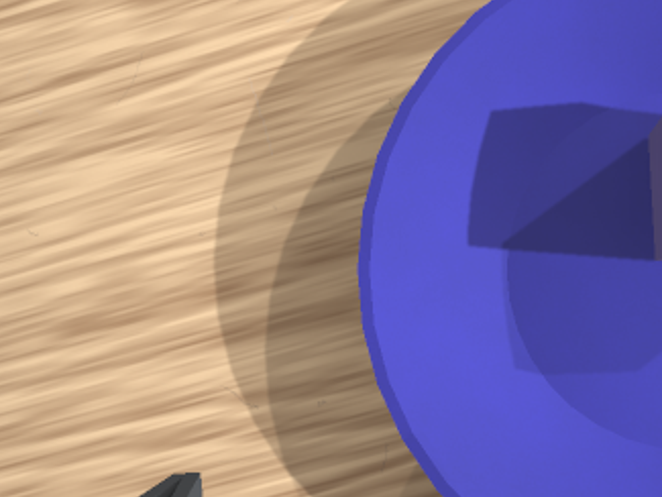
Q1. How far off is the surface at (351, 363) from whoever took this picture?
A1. 24.3 cm

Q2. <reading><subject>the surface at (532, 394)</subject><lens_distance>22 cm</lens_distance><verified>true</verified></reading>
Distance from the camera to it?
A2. 22 cm

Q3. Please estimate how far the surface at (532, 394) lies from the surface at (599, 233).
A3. 4.5 cm

